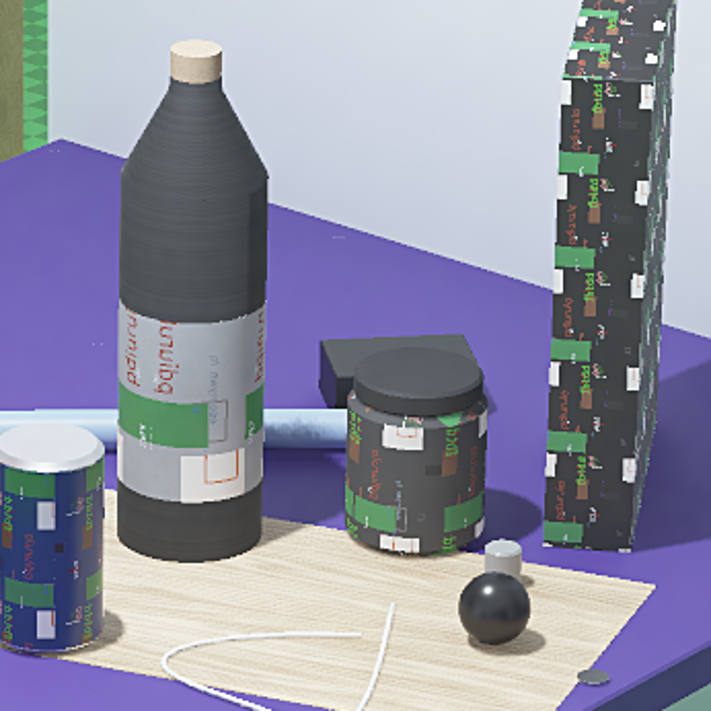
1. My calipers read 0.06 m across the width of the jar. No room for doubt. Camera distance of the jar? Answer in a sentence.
It's 2.68 m away.
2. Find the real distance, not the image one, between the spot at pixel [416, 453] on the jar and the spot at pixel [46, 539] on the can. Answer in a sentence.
It comes to 0.19 m.
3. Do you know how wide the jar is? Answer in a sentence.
No need to estimate: it's 0.06 m.
